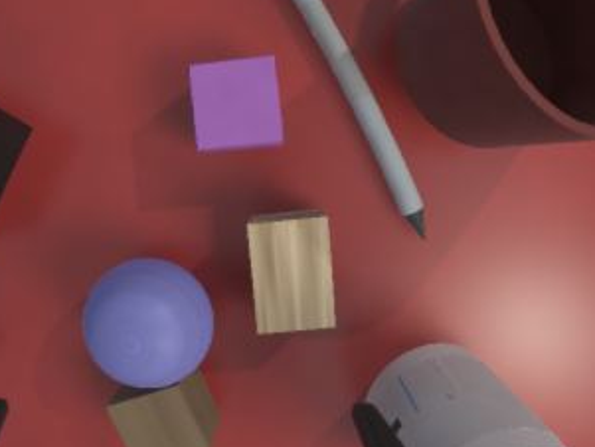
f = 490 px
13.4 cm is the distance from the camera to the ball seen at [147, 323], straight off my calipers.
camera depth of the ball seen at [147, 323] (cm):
13.4
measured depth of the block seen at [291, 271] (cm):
14.9
